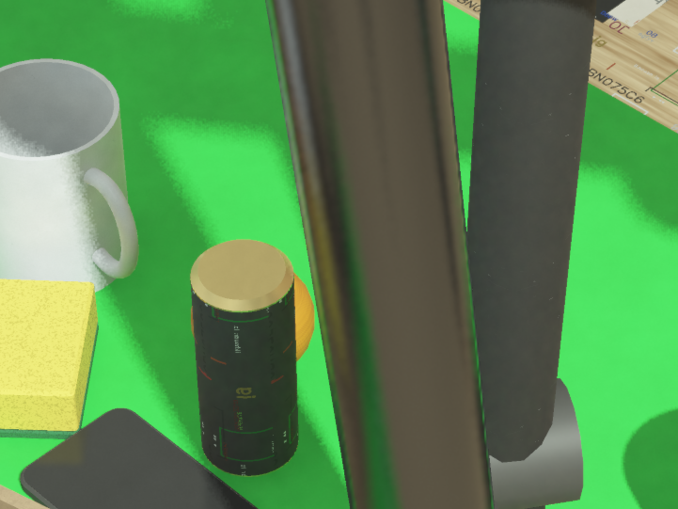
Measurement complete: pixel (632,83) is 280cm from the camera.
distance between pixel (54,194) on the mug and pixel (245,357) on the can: 18.1cm
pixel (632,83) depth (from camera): 280cm
